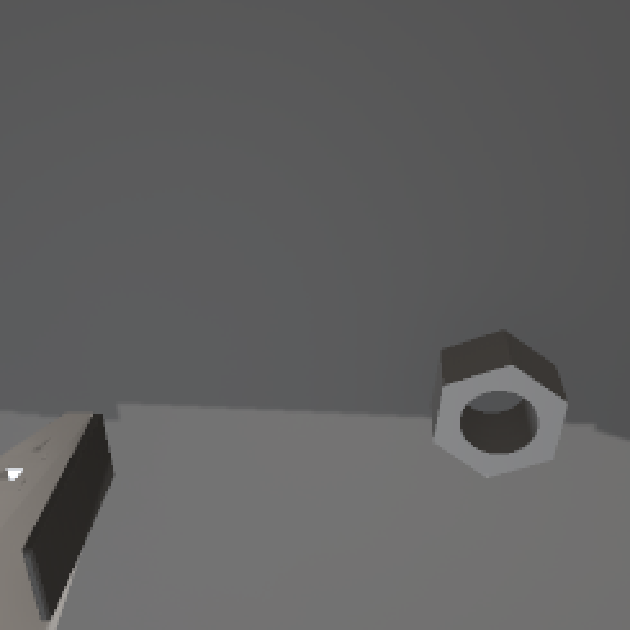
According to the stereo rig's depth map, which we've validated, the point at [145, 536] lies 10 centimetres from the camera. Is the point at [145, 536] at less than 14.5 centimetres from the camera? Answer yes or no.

Yes.

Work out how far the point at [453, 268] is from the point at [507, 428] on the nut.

1.9 centimetres.

